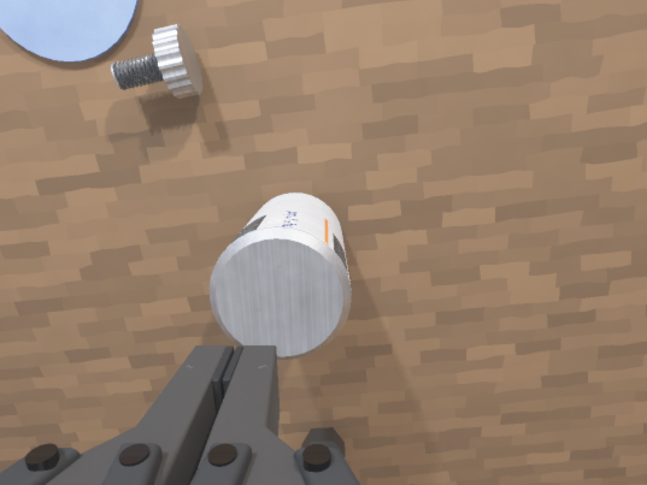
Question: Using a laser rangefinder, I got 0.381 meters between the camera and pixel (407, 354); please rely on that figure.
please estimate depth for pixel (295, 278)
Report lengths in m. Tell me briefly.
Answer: Depth: 0.217 meters.

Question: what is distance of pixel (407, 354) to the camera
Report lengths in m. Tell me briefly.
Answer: According to the information above, 0.381 meters.

